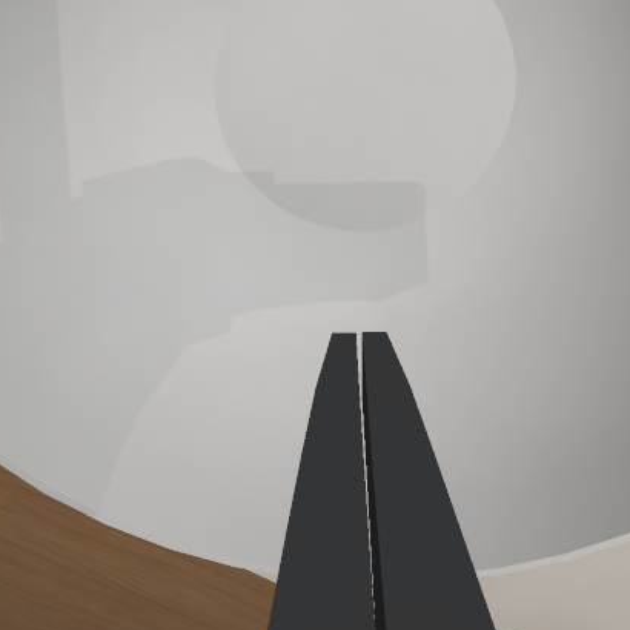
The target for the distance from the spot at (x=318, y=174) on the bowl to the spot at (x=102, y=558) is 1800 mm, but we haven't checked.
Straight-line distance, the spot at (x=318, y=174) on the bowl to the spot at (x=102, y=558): 1929 mm.
